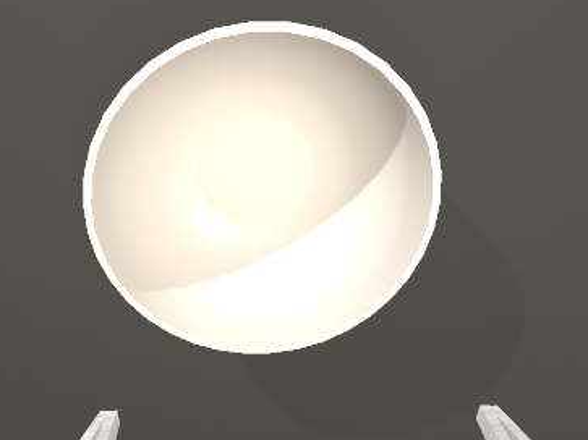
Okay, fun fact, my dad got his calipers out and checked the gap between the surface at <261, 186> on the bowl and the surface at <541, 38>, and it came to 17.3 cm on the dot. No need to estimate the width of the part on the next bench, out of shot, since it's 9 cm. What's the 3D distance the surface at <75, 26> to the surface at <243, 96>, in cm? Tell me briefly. It comes to 9.5 cm.
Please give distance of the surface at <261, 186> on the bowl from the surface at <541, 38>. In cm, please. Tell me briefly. Based on your figure, 17.3 cm.
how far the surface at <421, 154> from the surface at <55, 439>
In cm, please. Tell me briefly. It comes to 36.2 cm.
